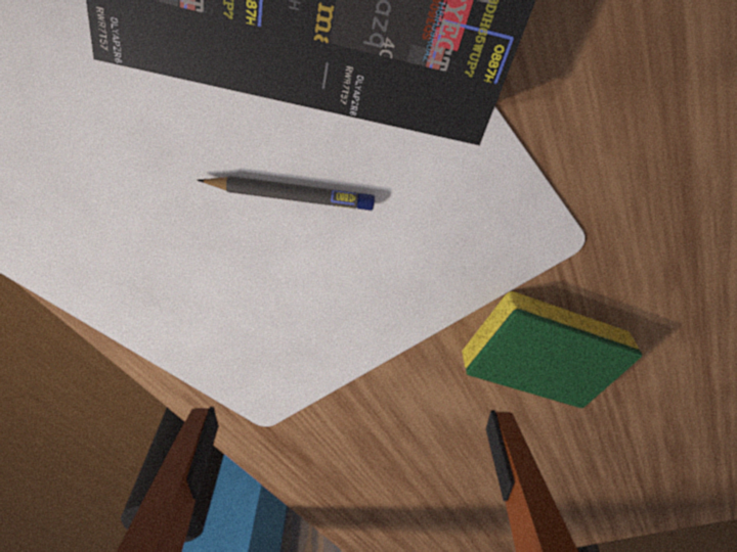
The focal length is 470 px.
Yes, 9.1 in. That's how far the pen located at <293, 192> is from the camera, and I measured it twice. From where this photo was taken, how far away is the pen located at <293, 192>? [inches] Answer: 9.1 in
